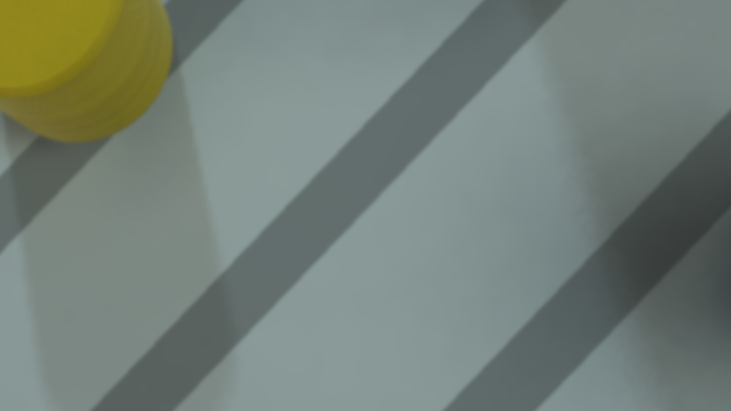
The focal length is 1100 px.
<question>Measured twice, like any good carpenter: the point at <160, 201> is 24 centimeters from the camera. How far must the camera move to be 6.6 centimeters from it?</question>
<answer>17.4 centimeters</answer>
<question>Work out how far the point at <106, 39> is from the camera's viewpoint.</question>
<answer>around 20.4 centimeters</answer>
